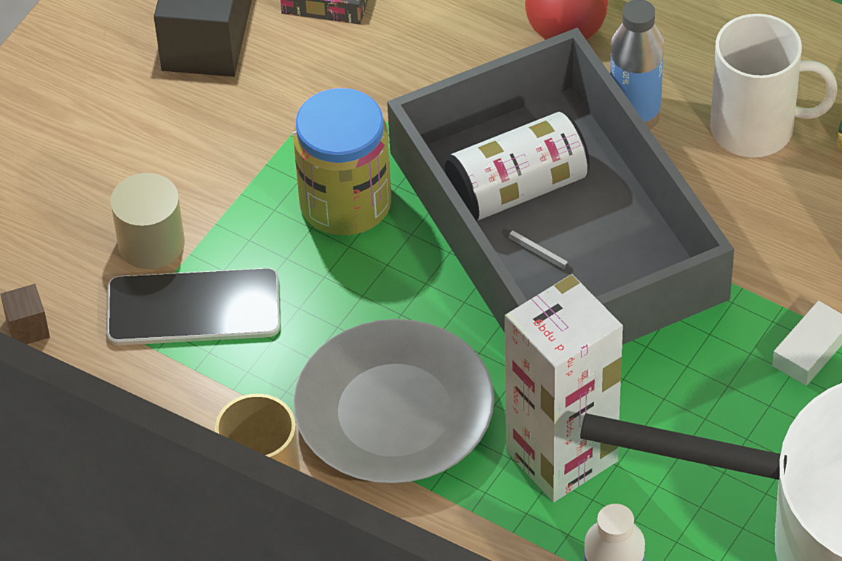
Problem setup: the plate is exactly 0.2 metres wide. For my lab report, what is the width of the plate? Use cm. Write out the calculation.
Real size ≈ 20.0 cm (your figure)
Answer: 20.0 cm
